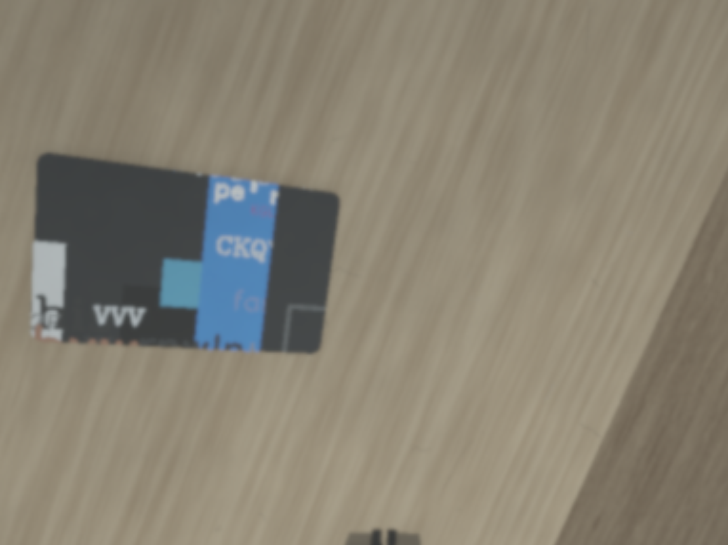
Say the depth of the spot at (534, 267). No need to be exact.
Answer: 26 centimetres
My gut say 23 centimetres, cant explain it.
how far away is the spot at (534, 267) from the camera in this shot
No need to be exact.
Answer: 26 centimetres
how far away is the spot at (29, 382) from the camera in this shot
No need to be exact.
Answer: 21 centimetres
